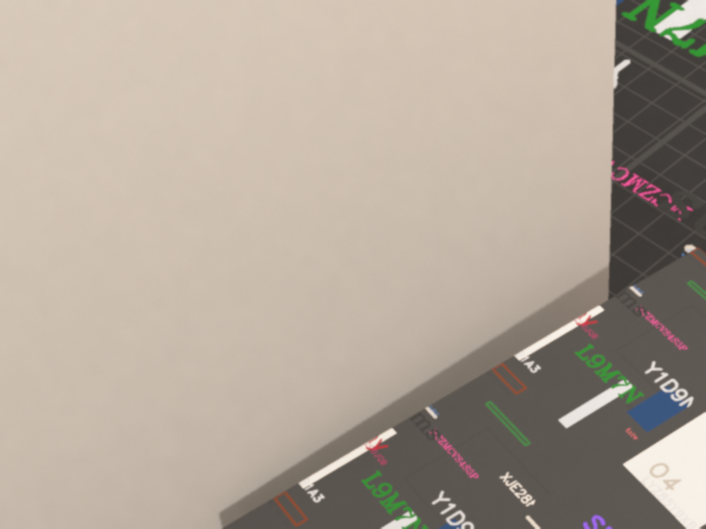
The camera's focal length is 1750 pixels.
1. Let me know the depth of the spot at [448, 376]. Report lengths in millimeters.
Around 536 millimeters.
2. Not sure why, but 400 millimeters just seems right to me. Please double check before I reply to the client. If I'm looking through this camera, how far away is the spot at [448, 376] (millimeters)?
Around 536 millimeters.
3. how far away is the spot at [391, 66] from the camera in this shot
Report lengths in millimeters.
Around 436 millimeters.
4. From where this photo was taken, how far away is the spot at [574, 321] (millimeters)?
Around 523 millimeters.
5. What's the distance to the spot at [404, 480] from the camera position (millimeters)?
Around 490 millimeters.
